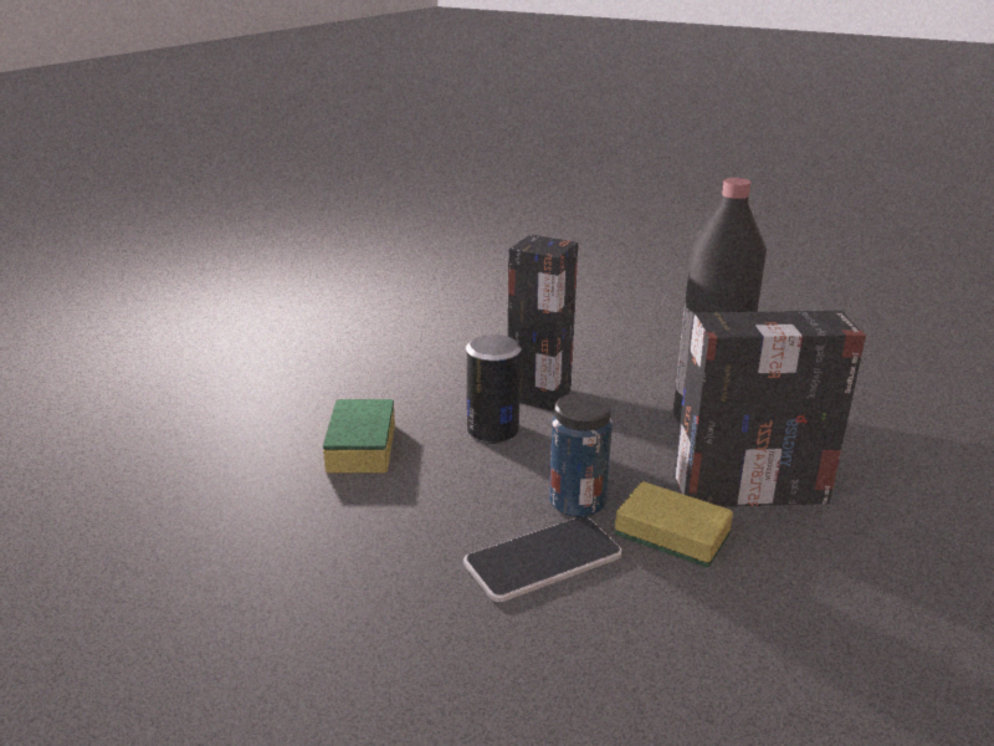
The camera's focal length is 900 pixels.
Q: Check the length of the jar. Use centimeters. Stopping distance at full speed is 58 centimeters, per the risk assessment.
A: 13.3
